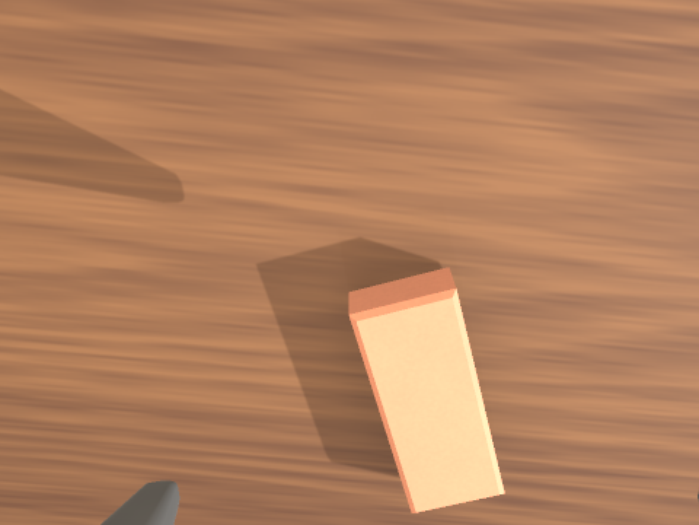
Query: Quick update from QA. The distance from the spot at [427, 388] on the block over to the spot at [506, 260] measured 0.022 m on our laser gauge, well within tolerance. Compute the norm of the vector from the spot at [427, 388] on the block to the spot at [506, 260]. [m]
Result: 0.022
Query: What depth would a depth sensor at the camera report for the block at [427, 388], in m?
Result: 0.096
